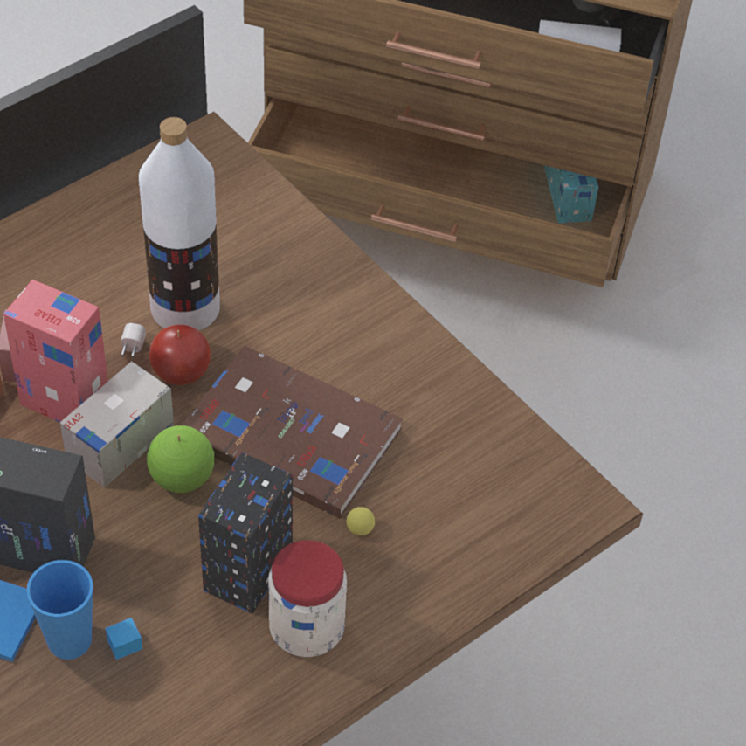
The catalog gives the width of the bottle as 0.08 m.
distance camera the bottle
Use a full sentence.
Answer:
The bottle has a depth from the camera of 1.92 m.
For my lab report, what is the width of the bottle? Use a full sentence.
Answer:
The bottle measures 0.08 m across.
